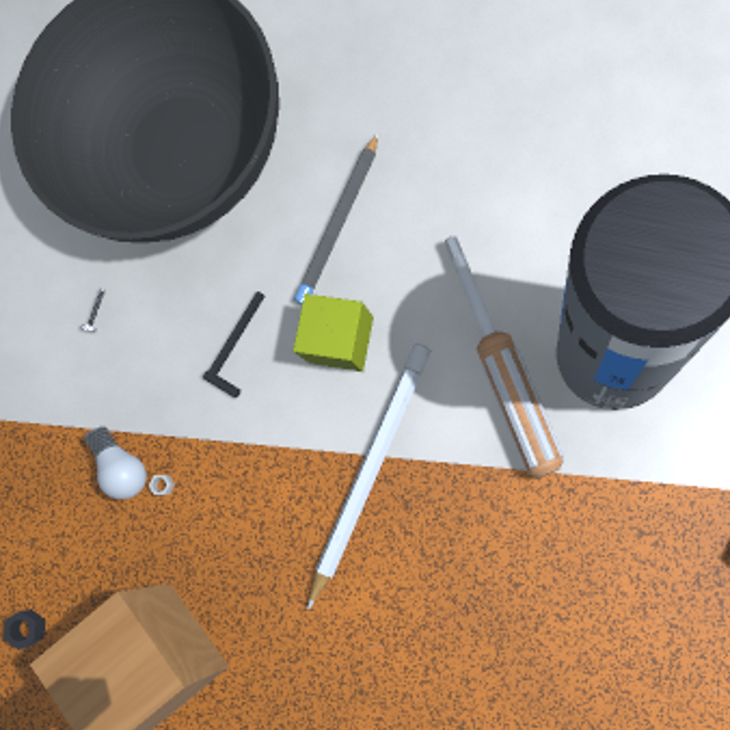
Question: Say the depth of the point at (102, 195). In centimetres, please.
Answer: Approximately 41.5cm

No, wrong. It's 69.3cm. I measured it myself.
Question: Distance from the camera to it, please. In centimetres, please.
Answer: 69.3cm

